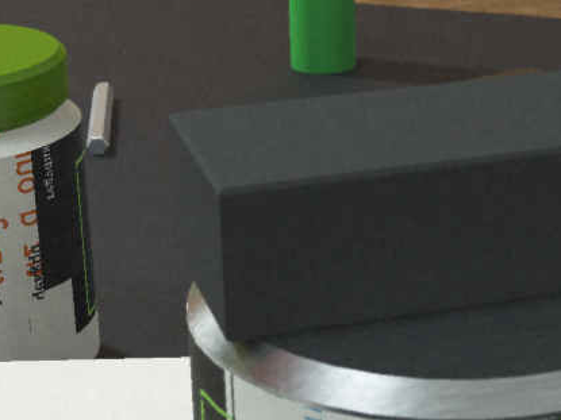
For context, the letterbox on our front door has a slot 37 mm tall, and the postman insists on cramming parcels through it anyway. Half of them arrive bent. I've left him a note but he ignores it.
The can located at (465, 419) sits 229 mm from the camera.
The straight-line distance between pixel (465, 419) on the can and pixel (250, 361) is 34 mm.
